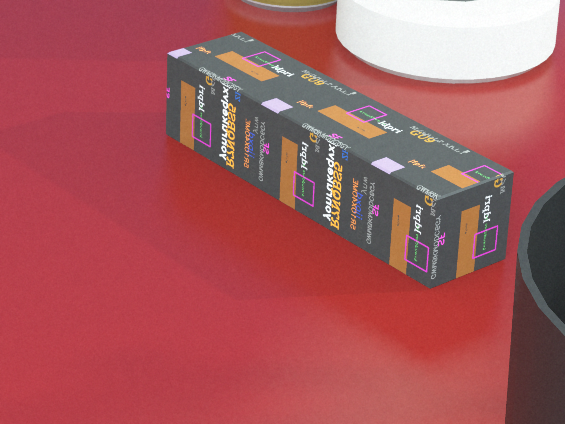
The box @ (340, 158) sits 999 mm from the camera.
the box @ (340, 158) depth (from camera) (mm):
999
